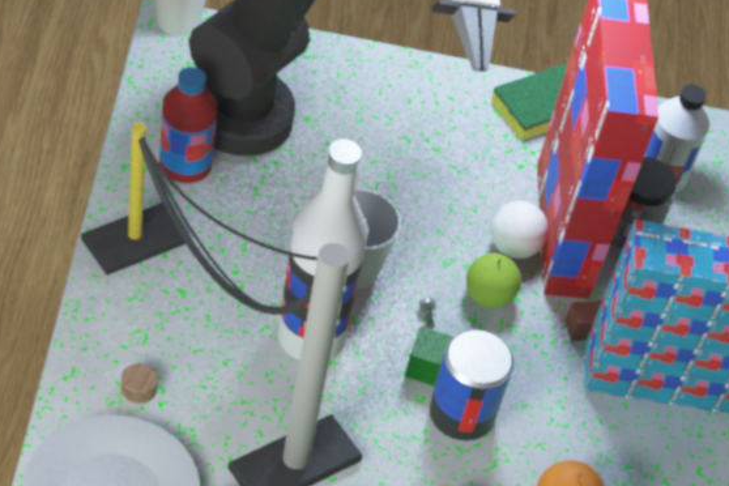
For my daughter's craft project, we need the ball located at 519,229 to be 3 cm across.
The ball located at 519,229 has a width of 6 cm.
